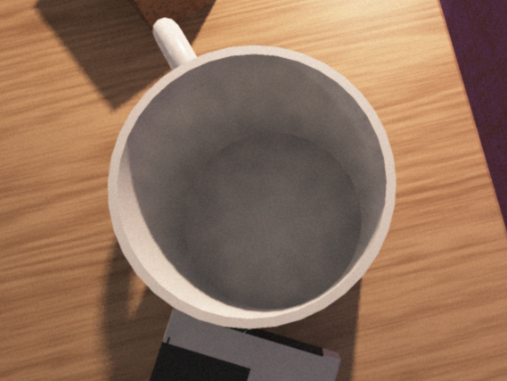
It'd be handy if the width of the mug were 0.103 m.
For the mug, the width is 0.09 m.
